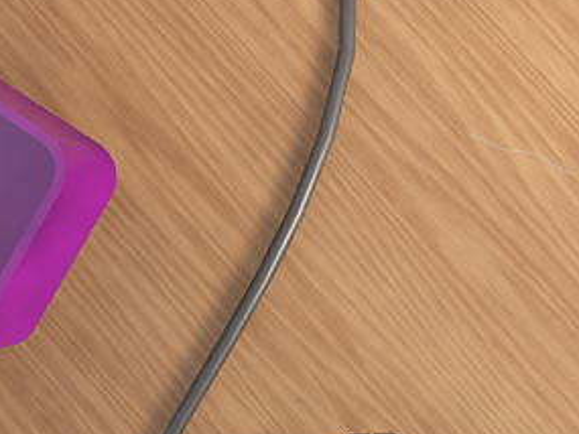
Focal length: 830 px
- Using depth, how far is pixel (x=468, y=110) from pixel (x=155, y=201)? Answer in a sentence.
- Taking depth into account, pixel (x=468, y=110) and pixel (x=155, y=201) are 9.7 centimetres apart.
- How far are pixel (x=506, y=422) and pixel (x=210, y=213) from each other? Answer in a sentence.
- Measured point to point, pixel (x=506, y=422) and pixel (x=210, y=213) are 10.7 centimetres apart.
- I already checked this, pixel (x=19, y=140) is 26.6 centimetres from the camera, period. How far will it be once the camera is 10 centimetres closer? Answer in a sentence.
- It works out to 16.6 centimetres.
